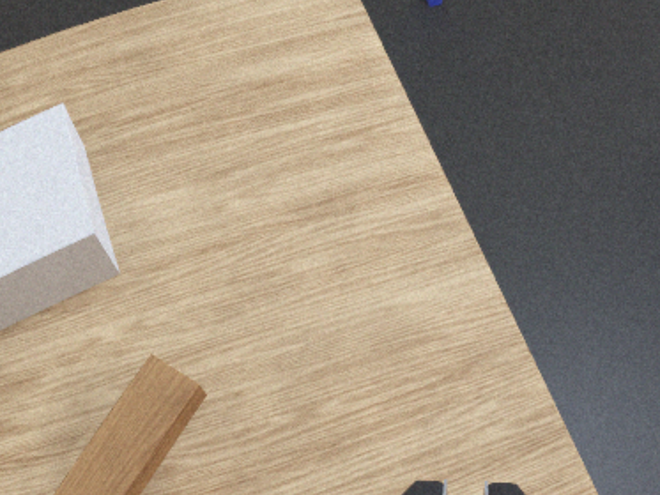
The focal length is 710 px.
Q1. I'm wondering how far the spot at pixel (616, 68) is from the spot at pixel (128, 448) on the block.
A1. 155.8 centimeters

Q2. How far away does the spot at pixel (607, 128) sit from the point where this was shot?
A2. 149.8 centimeters

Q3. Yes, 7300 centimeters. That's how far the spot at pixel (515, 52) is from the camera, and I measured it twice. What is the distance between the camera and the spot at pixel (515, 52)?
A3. About 165 centimeters, going by the photo. Is 7300 centimeters a typo?

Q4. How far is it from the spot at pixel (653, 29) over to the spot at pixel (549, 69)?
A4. 36 centimeters

